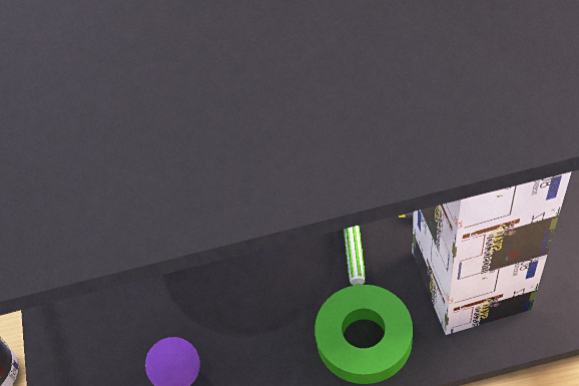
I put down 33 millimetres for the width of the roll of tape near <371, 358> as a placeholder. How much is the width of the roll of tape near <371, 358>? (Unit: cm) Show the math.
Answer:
Distance from the camera ≈ 66.2 cm
Opposite edges: (316, 334), (412, 334)
Size in the image = 412 - 316 = 96 px
Focal length ≈ 910 px
Real size = distance from the camera × size in the image / focal length = 66.2 × 96 / 910 = 7.0 cm
